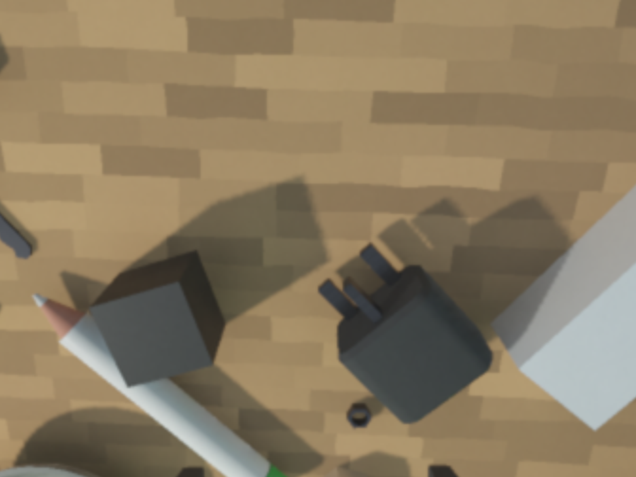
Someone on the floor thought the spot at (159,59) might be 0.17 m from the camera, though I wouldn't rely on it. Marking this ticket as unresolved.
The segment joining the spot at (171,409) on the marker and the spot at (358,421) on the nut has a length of 0.082 m.
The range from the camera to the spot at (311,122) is 0.223 m.
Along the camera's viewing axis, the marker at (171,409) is 0.243 m out.
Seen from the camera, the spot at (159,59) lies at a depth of 0.216 m.
